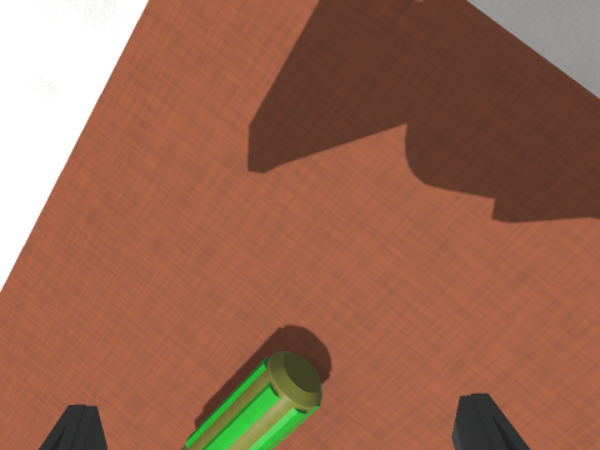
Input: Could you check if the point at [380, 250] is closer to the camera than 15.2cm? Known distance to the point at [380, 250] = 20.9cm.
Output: no
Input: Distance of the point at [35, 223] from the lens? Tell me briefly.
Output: The depth is 24.7cm.
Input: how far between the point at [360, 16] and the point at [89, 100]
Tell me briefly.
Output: Straight line: 11cm.
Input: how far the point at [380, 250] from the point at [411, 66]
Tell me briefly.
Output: I get 6.4cm.
